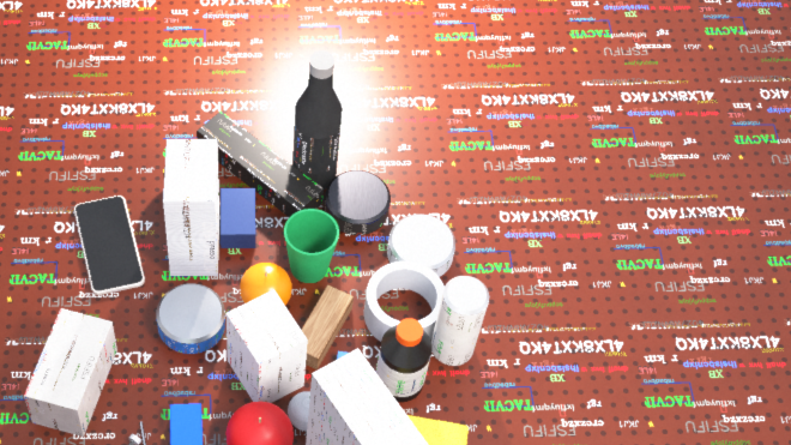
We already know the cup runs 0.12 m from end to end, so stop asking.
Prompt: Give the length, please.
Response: 0.12 m.

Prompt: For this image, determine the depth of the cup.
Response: 2.21 m.

